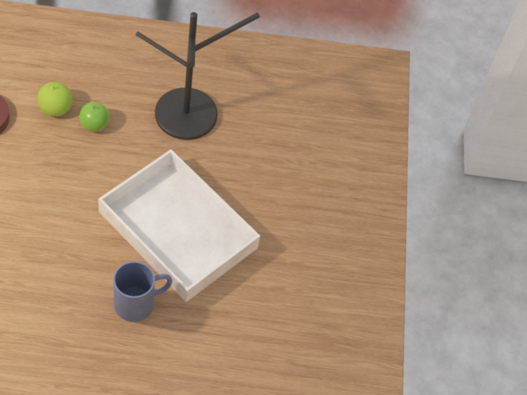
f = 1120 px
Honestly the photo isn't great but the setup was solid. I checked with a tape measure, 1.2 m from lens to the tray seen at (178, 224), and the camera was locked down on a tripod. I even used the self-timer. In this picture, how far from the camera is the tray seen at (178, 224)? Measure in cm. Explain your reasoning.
Depth = 120.0 cm (given)
No estimate is needed, so the answer is 120.0 cm.
